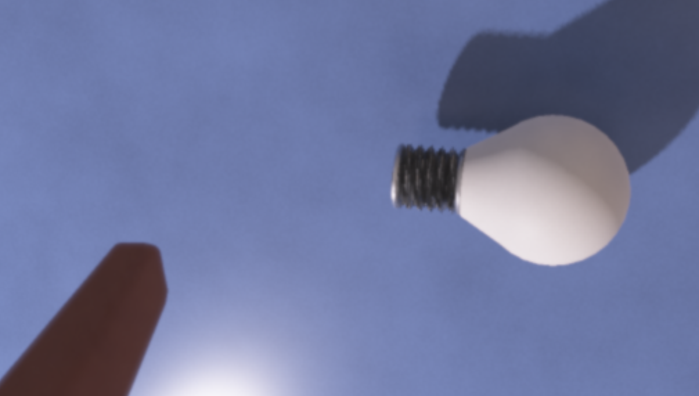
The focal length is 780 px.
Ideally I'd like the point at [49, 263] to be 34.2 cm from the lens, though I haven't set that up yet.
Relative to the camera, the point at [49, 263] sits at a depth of 25.2 cm.
